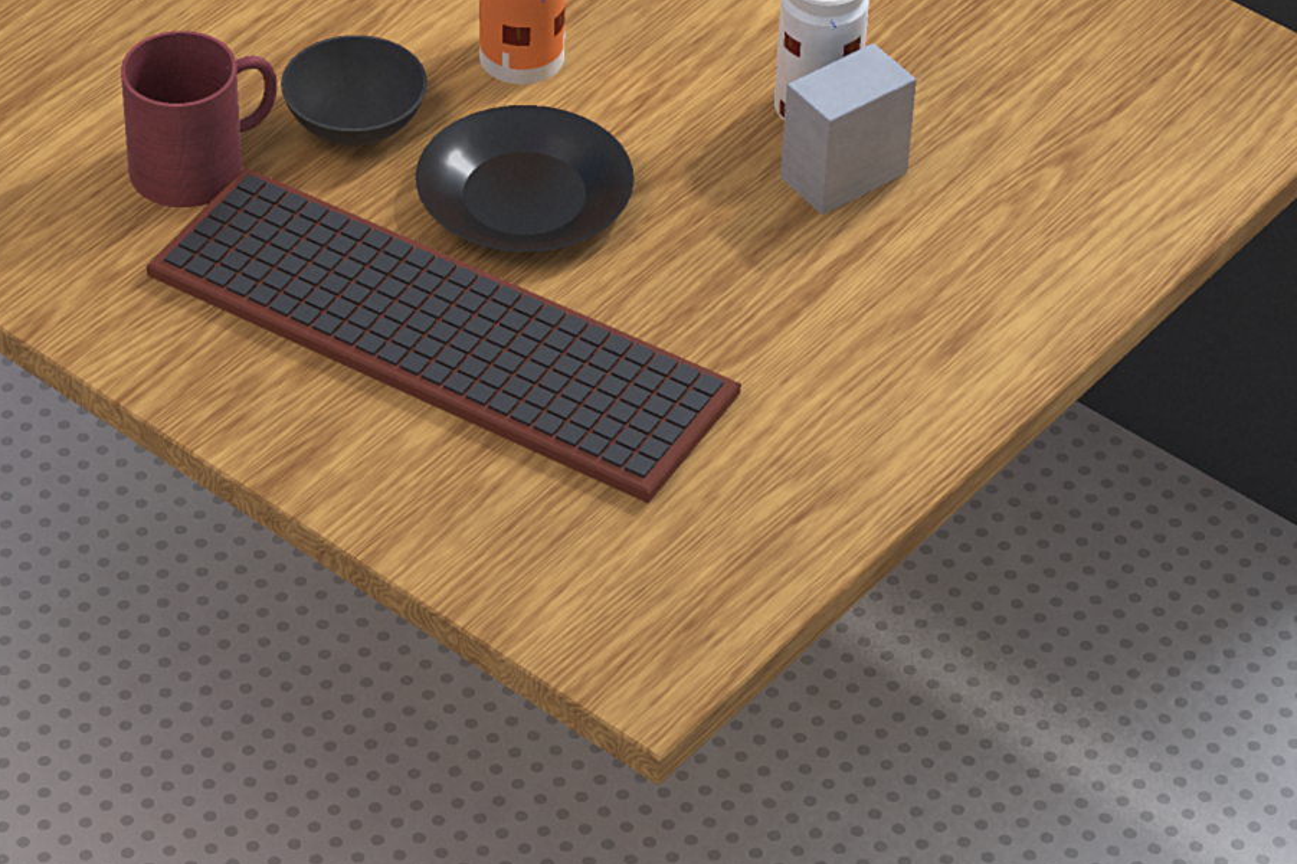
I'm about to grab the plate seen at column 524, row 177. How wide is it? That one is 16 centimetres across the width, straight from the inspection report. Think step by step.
Actual size = 16.0 cm (your figure)
There's nothing to calculate: the width is 16.0 cm.
